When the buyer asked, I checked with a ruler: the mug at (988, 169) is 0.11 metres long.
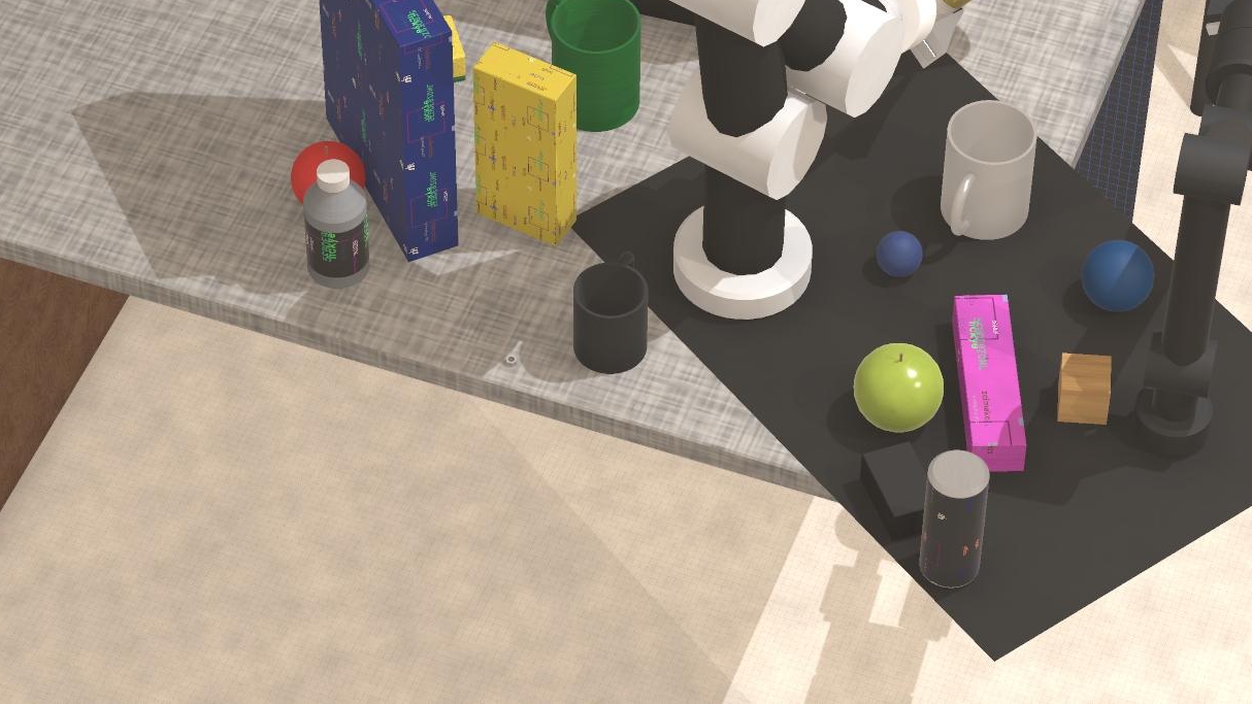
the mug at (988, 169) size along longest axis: 0.11 metres
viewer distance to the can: 3.22 metres
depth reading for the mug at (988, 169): 3.46 metres
